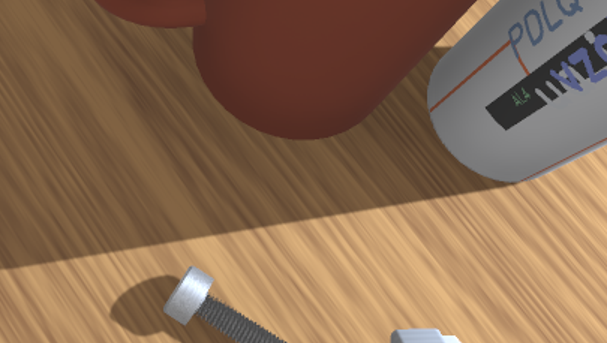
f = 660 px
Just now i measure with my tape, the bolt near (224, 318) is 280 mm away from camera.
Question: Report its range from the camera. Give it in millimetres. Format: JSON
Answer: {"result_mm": 280}

